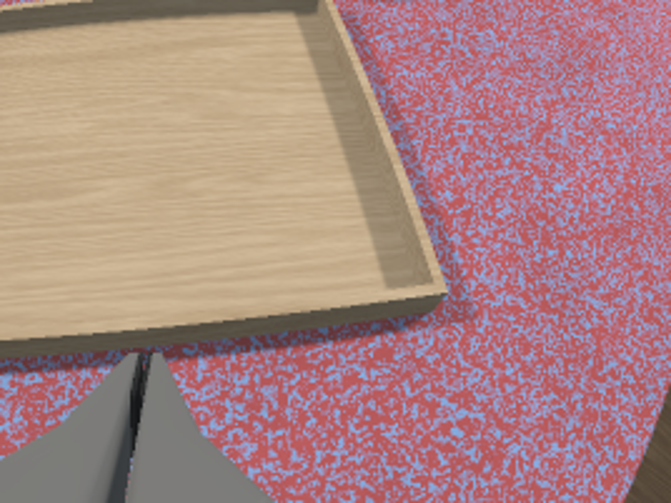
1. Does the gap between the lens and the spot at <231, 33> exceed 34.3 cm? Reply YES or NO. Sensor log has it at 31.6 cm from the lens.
NO
